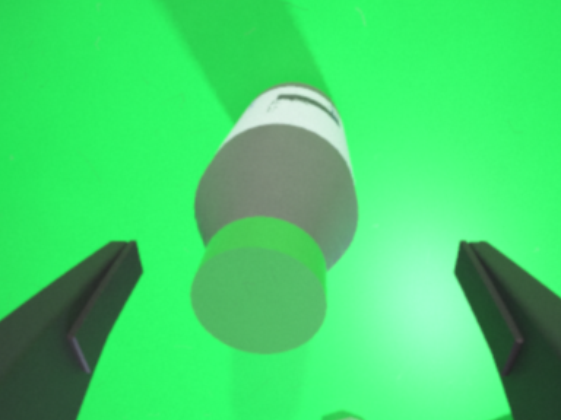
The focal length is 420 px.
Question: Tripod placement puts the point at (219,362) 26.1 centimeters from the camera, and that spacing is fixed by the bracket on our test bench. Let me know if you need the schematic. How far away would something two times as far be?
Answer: It works out to 52.2 centimeters.

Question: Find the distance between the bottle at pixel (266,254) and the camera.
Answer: 7.4 centimeters from the camera.

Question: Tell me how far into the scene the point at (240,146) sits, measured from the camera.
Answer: Depth: 10.3 centimeters.

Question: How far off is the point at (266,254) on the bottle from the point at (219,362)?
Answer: I get 21.1 centimeters.

